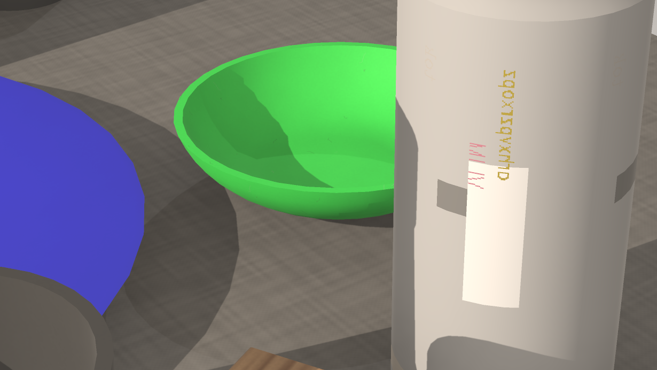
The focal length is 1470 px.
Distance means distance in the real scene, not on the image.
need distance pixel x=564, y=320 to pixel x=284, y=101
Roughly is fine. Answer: ~20 centimeters
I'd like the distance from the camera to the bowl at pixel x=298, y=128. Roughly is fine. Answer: Around 54 centimeters.
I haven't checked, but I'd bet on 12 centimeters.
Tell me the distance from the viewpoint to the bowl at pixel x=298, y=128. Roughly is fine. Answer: That's 54 centimeters.
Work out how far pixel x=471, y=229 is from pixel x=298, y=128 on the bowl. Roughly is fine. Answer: About 19 centimeters, straight-line.
